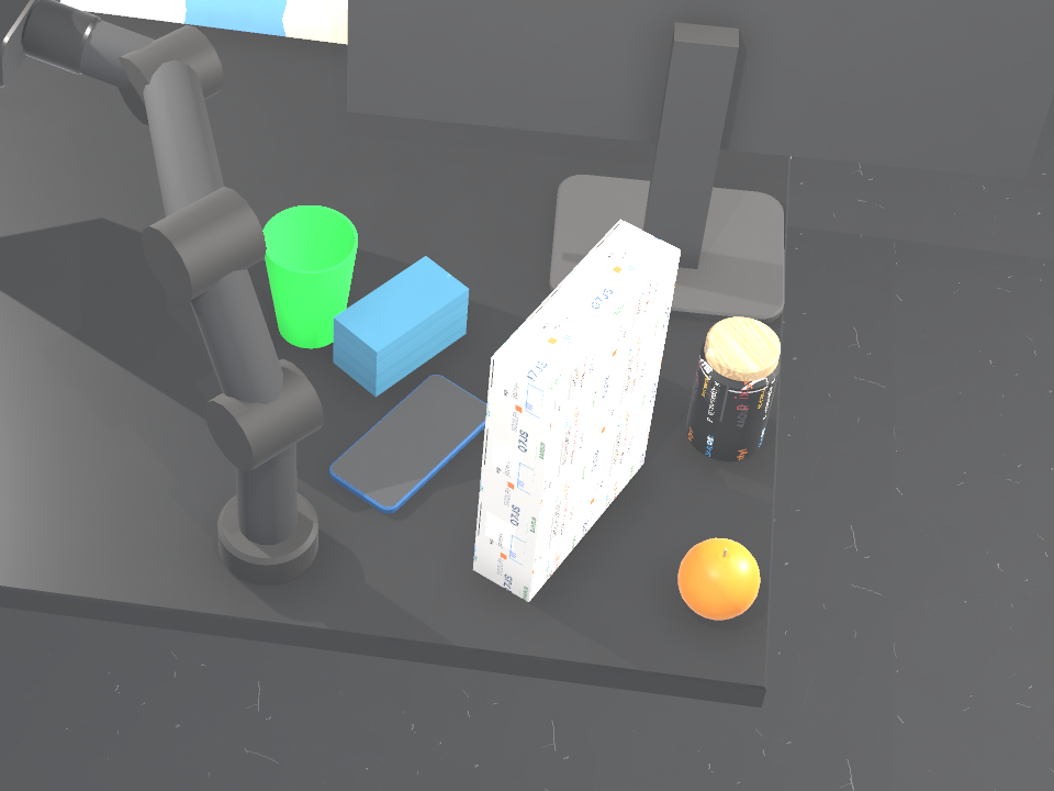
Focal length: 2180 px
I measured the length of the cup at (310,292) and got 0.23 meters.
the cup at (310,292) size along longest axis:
0.23 meters
